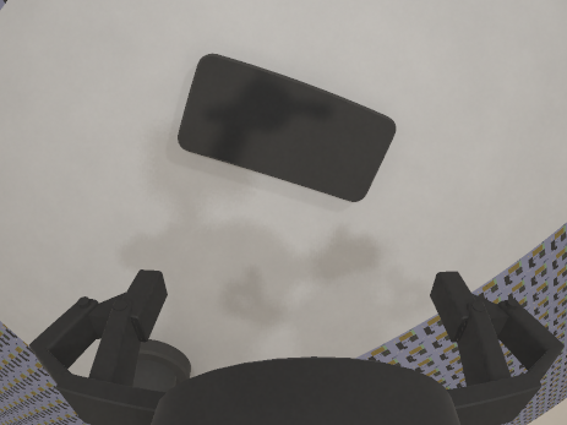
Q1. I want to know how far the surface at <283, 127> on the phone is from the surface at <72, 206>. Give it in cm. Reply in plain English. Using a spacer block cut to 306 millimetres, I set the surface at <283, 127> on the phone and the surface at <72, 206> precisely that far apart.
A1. Using the given value, 30.6 cm.

